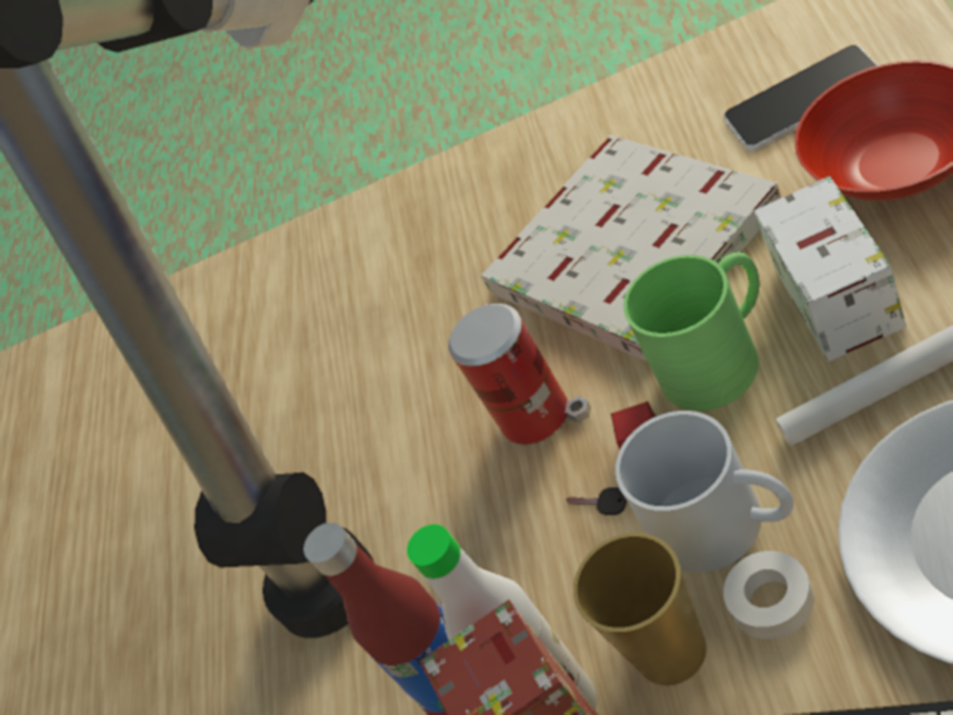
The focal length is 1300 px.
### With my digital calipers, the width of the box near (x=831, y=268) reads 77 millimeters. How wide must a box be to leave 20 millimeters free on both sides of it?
117 millimeters

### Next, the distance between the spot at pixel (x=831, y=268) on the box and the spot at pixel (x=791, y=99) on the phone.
About 310 millimeters

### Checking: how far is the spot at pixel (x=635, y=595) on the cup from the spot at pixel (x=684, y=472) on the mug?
About 128 millimeters

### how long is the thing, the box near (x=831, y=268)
About 142 millimeters

